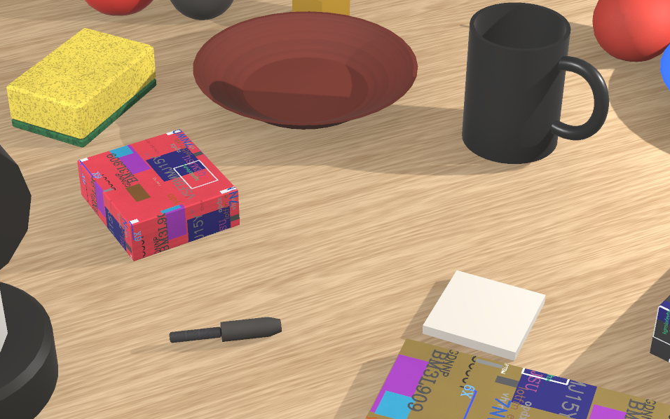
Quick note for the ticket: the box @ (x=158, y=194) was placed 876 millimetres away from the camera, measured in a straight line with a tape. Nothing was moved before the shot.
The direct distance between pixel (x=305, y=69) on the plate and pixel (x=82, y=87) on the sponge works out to 175 millimetres.
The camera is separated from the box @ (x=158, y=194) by 876 millimetres.
